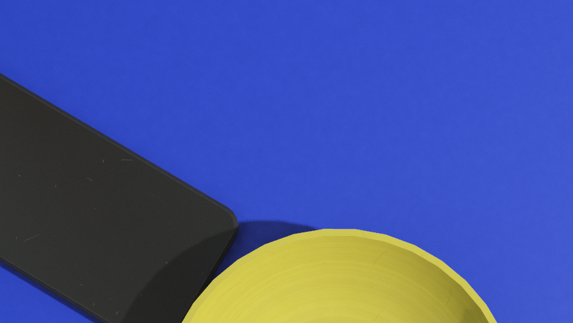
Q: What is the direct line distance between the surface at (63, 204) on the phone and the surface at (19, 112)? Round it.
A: 2 in
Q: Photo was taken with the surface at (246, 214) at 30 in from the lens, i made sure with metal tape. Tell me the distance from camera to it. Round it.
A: 30 in
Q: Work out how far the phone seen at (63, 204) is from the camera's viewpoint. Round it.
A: 30 in
